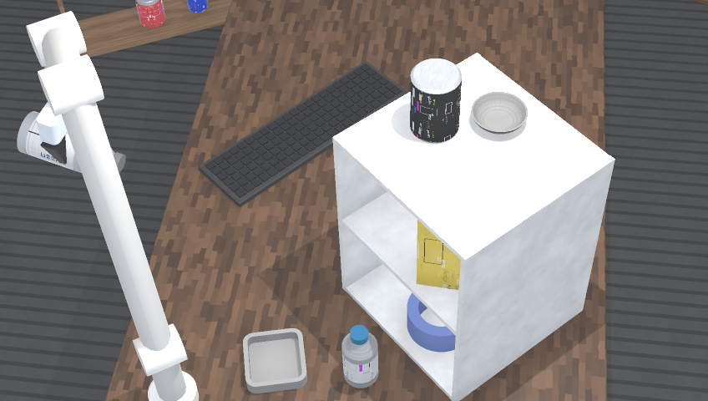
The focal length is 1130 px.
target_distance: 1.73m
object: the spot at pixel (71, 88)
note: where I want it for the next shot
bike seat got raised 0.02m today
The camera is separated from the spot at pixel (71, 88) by 1.42m.
